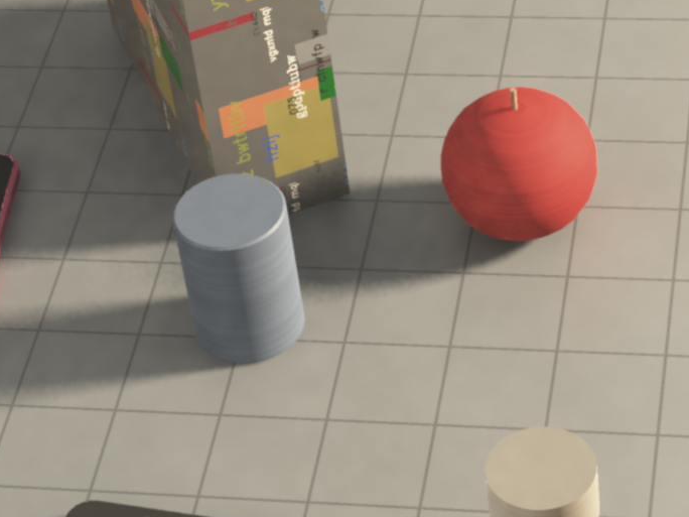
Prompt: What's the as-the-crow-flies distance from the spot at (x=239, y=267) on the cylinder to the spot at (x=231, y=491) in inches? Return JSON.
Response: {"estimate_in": 3.5}

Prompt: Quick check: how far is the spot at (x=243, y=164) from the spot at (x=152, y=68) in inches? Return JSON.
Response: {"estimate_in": 3.6}

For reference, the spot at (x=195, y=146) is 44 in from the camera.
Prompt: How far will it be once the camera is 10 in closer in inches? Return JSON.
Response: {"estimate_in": 34}

